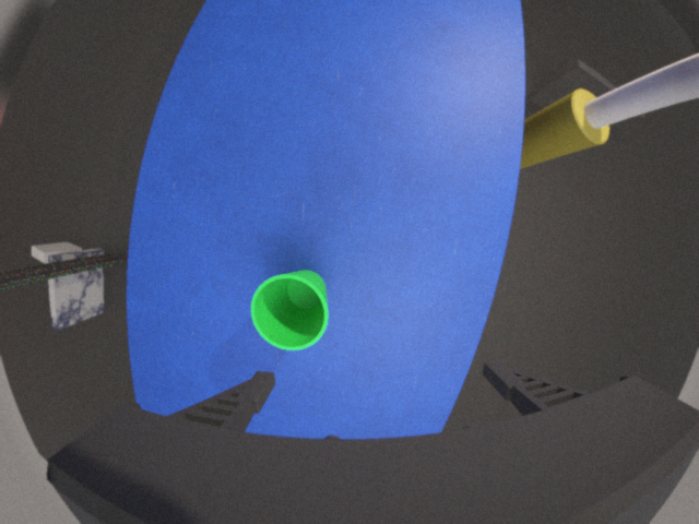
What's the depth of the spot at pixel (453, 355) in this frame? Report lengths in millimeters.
roughly 329 millimeters

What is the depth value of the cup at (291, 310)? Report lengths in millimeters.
roughly 301 millimeters

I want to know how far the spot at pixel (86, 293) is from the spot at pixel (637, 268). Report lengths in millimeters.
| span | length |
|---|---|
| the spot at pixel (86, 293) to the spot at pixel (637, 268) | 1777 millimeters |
1777 millimeters

